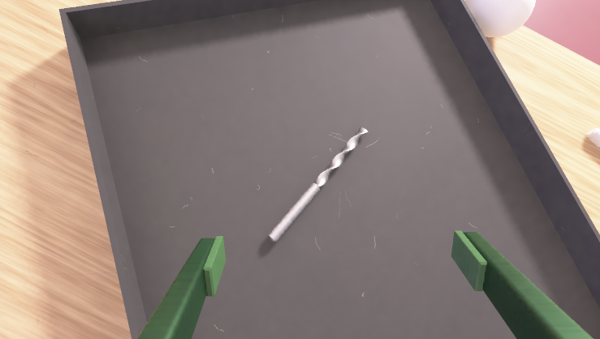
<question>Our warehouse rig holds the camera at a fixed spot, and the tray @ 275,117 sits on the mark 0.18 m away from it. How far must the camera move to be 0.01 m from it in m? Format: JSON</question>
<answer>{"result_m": 0.17}</answer>
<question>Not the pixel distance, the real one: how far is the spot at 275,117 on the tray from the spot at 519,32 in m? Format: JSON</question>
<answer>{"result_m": 0.174}</answer>
